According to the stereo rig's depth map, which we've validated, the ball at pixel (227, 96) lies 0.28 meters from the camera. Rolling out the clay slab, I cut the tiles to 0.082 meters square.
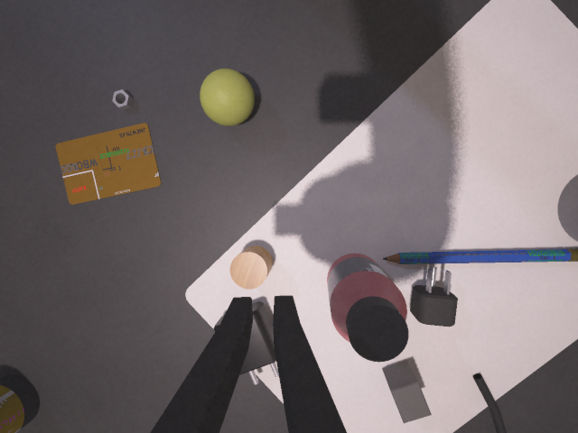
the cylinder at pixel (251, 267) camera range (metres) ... 0.31
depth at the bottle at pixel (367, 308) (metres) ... 0.21
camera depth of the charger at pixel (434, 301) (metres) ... 0.29
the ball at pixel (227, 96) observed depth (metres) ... 0.28
